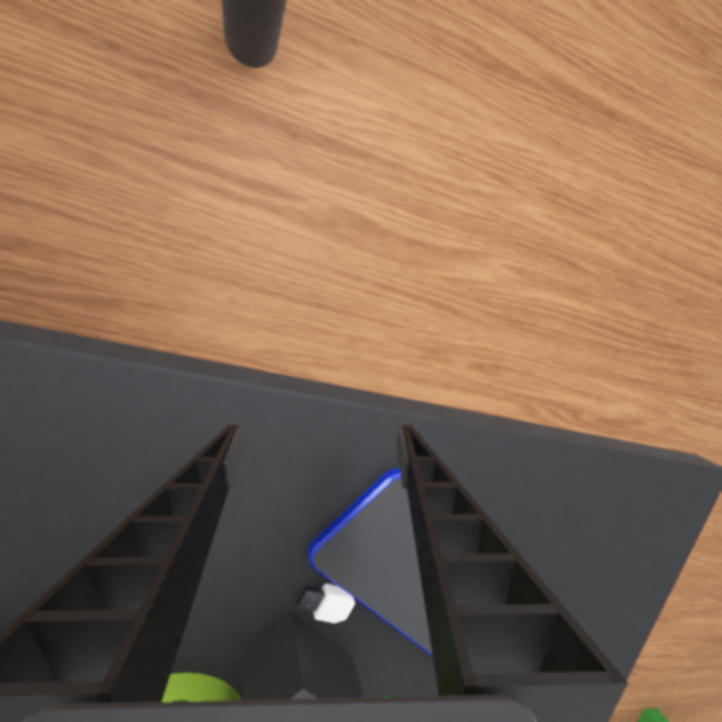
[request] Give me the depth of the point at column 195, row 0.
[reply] It's 69.2 centimeters away.
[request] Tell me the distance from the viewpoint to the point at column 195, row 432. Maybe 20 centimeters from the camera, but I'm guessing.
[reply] Close to 20.3 centimeters.
